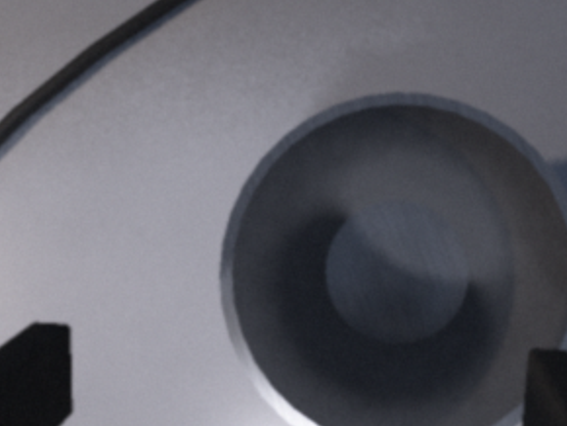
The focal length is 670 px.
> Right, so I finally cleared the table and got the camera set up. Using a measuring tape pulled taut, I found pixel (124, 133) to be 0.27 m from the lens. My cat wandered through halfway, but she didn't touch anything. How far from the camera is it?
0.27 m
